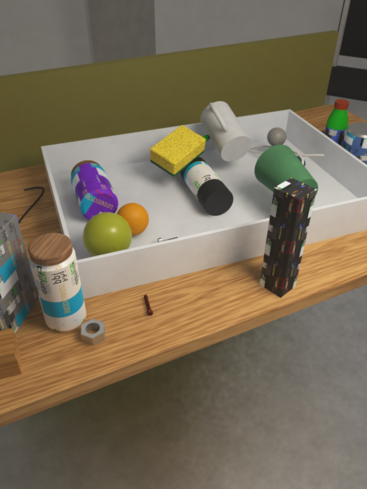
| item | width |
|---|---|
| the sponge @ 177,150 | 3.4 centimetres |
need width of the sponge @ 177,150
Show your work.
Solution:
Actual size ≈ 3.4 cm (your figure)
There's nothing to calculate: the width is 3.4 cm.
